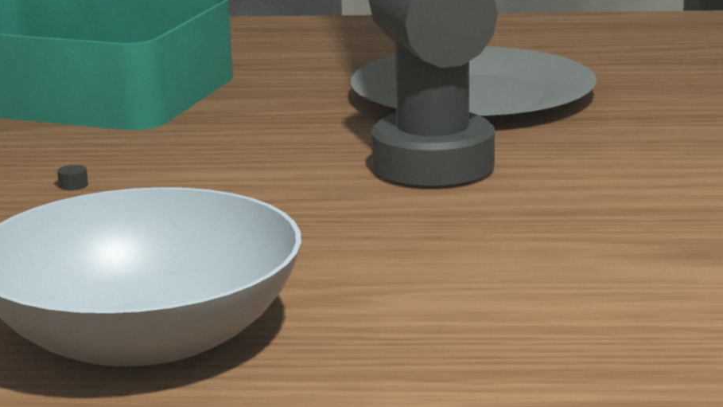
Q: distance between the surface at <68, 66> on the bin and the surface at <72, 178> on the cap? 165 mm.
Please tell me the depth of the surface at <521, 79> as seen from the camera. 1409 mm.
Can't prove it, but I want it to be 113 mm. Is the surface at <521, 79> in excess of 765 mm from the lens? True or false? True.
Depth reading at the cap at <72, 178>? 1178 mm.
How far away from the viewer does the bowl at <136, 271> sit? 1000 mm.
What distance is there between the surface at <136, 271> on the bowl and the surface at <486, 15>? 319 mm.
